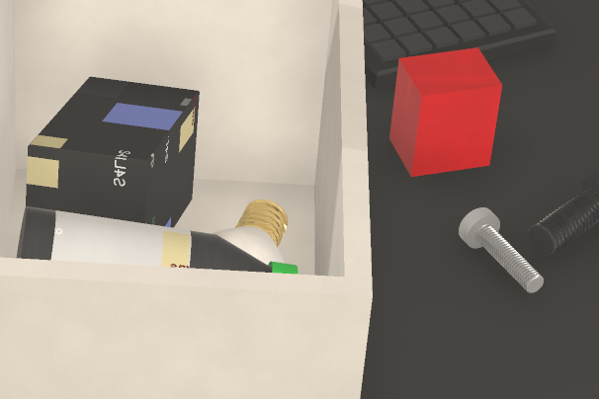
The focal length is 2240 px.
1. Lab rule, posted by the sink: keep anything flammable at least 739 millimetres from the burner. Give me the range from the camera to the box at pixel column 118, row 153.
1154 millimetres
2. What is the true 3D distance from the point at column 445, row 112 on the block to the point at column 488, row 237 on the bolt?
85 millimetres
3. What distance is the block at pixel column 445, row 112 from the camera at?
1302 millimetres
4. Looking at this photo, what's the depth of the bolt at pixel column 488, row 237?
1262 millimetres
